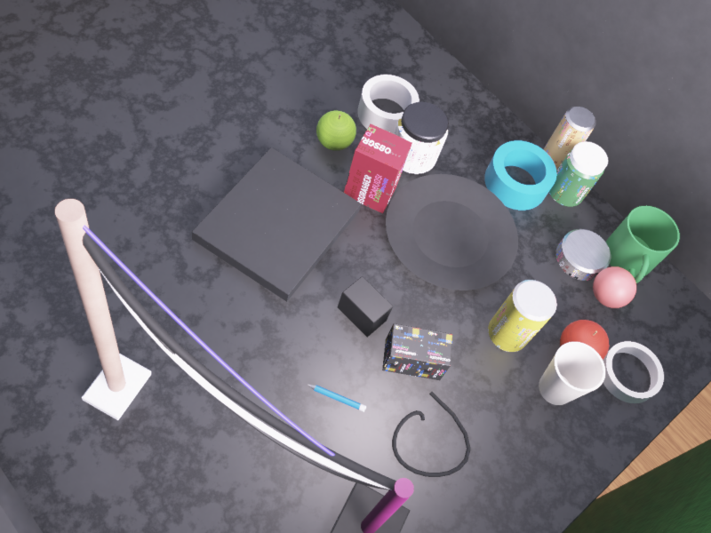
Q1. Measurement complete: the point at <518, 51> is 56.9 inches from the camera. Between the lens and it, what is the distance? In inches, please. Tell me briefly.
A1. Using the given value, 56.9 inches.

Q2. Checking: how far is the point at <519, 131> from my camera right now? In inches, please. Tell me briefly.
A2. That's 49.7 inches.

